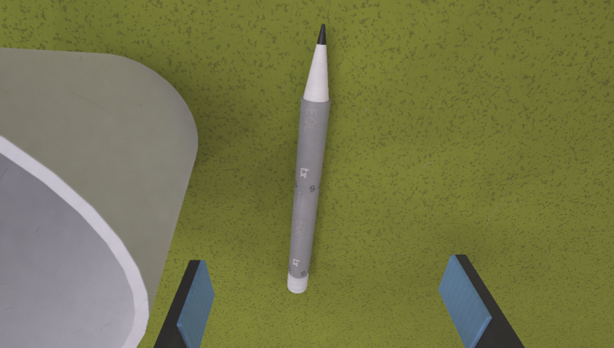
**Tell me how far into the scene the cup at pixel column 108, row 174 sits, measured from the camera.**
2.3 inches.

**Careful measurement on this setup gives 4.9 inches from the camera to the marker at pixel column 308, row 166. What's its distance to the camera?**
4.9 inches.

